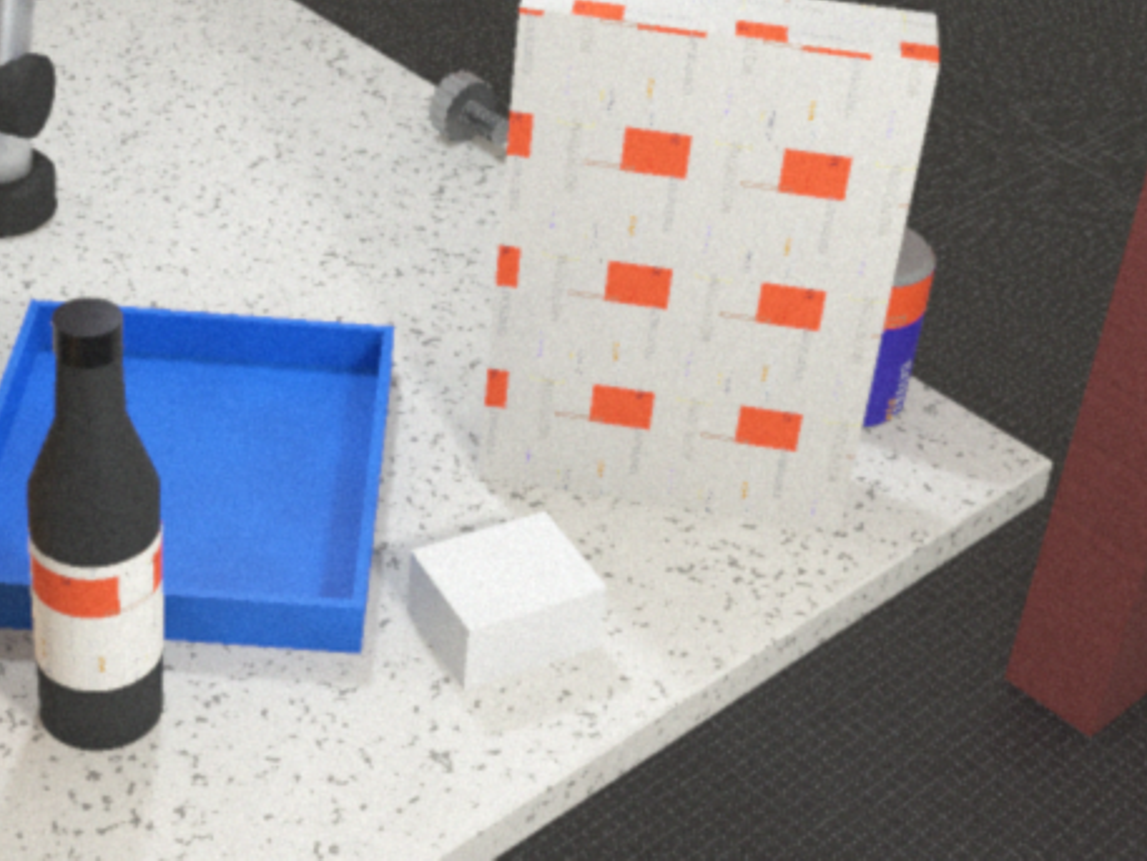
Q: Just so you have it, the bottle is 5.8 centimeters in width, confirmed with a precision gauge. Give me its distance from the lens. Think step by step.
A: Actual size ≈ 5.8 cm (your figure)
Endpoints: (29, 525), (160, 521)
Size in the image = √((160 - 29)² + (525 - 521)²) = 131 px
Focal length ≈ 2110 px
Distance = focal length · actual size / size in the image = 2110 · 5.8 / 131 = 93.4 cm
